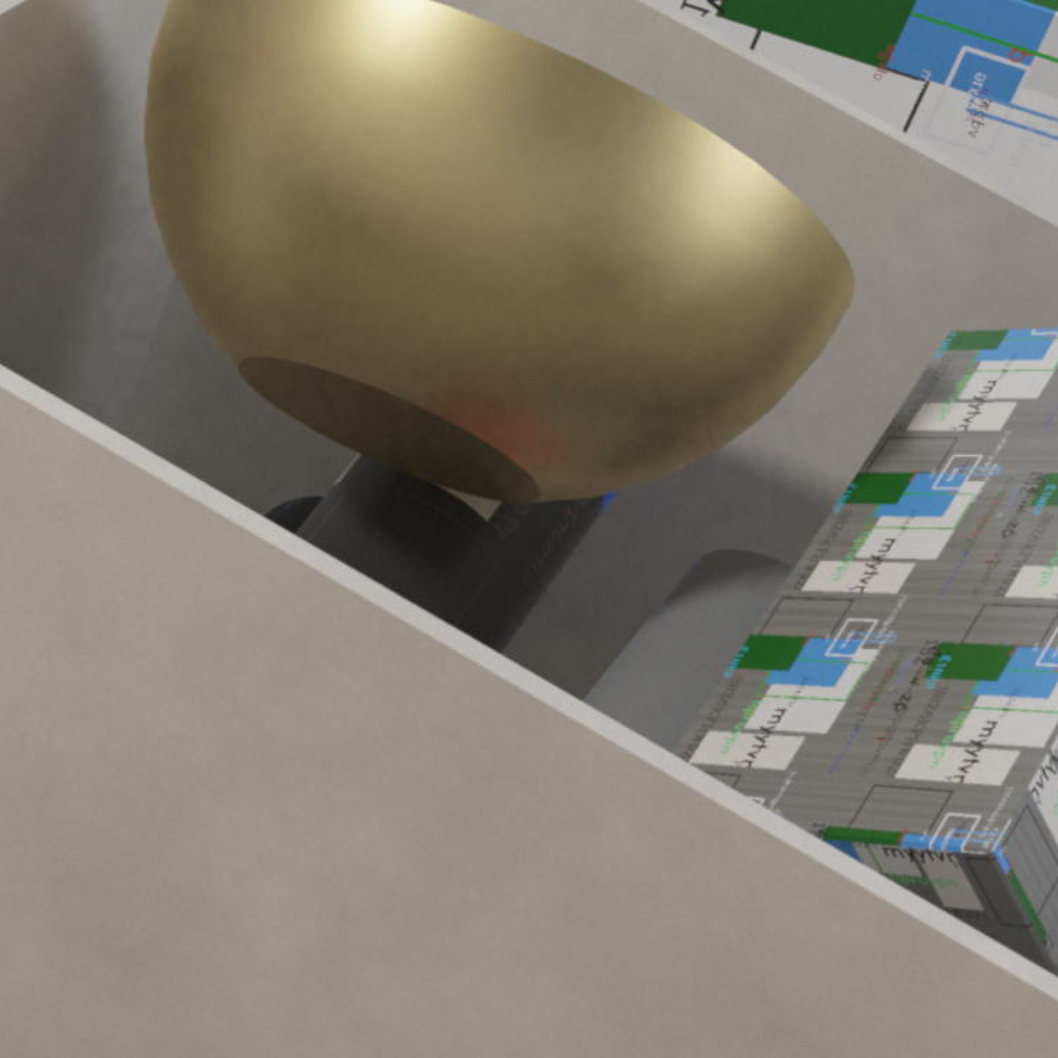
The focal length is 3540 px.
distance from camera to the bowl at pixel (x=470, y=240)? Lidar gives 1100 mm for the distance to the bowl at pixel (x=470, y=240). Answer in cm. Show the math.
Distance = 110.0 cm (as stated)
So the depth is 110.0 cm.
